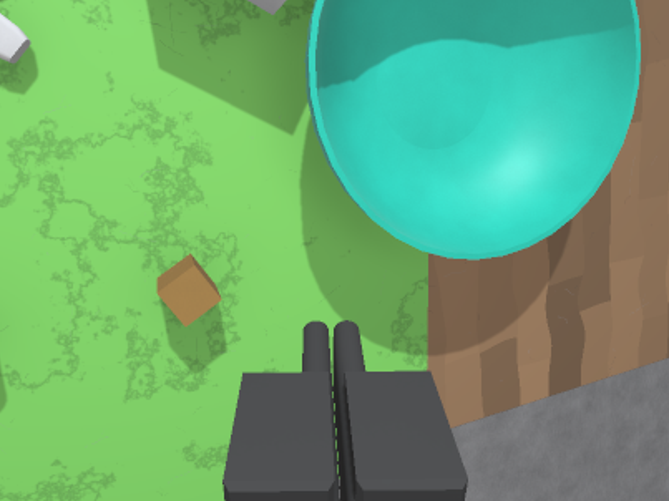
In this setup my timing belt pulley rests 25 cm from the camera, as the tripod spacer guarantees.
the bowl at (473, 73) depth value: 29 cm
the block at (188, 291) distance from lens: 24 cm
